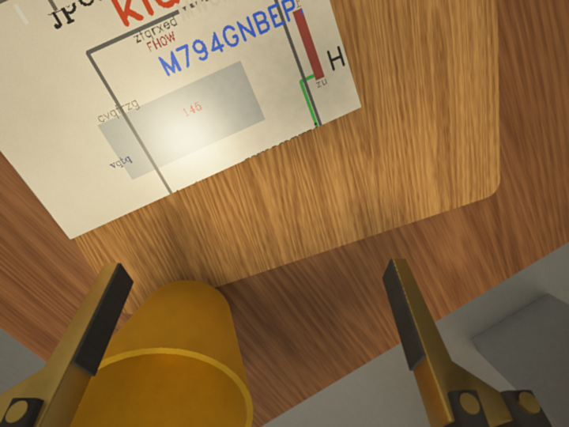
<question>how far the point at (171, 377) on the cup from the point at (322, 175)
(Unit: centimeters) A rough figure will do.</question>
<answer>Close to 17 cm.</answer>
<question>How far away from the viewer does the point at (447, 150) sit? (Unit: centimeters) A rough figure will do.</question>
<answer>19 cm or so.</answer>
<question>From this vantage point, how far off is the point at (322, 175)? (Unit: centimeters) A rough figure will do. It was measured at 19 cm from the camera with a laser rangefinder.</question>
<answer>From what you told me, 19 cm.</answer>
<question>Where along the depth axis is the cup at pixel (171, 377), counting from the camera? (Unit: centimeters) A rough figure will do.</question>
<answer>That's 20 cm.</answer>
